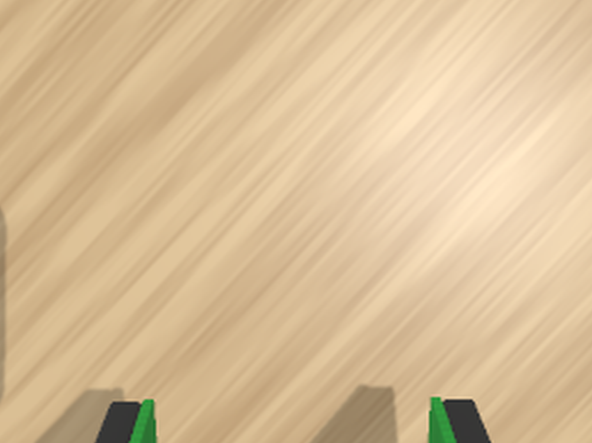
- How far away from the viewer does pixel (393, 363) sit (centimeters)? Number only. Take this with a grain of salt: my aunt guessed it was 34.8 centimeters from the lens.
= 17.4
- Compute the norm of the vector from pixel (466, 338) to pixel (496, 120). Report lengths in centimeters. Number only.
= 3.9
